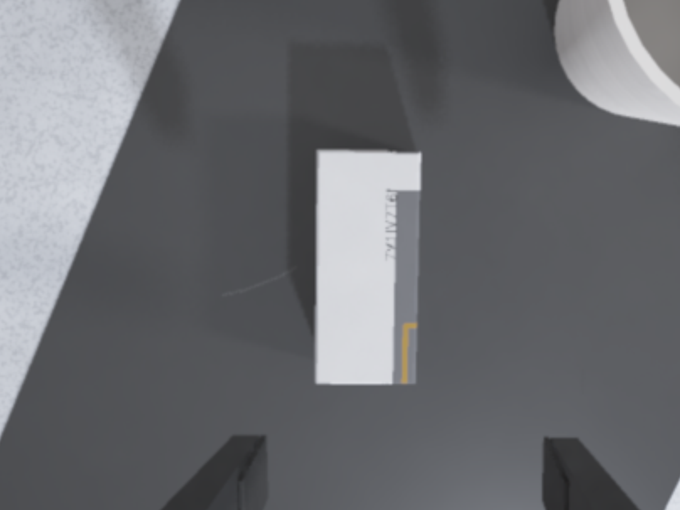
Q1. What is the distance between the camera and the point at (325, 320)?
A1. 205 millimeters

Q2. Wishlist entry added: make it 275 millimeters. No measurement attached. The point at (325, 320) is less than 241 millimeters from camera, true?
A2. yes

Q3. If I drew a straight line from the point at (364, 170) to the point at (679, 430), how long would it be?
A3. 156 millimeters

